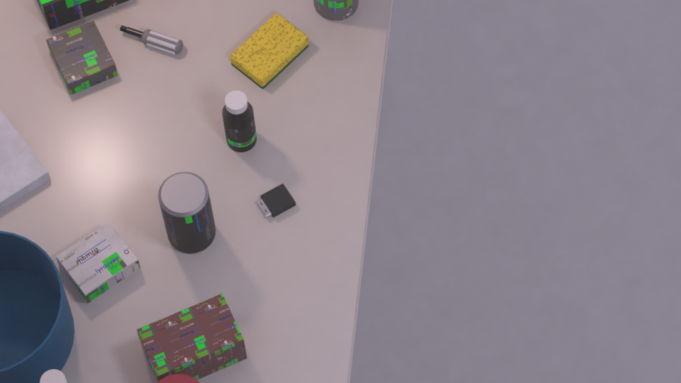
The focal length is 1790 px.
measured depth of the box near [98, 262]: 239 centimetres
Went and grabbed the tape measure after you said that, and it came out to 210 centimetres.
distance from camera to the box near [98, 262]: 210 centimetres
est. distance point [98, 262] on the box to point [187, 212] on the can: 14 centimetres
